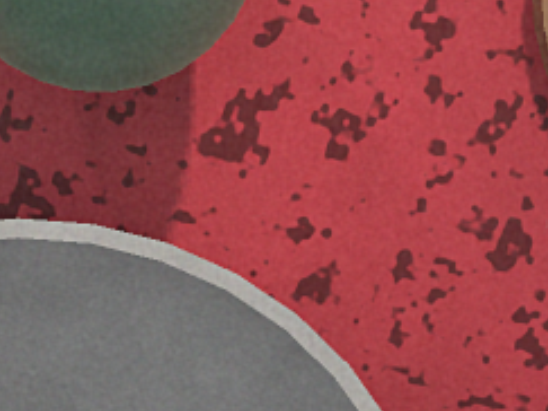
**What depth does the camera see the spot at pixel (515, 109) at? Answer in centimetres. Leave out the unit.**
15.8

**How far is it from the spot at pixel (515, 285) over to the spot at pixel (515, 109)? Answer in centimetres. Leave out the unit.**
3.7

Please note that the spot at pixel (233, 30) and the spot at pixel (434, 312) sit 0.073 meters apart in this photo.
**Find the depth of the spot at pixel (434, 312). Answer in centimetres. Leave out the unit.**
16.3

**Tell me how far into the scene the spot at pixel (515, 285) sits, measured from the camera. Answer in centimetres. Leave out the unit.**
16.4

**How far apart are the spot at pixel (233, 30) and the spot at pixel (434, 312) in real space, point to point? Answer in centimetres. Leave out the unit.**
7.3

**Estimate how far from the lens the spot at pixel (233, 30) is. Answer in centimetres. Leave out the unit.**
14.6

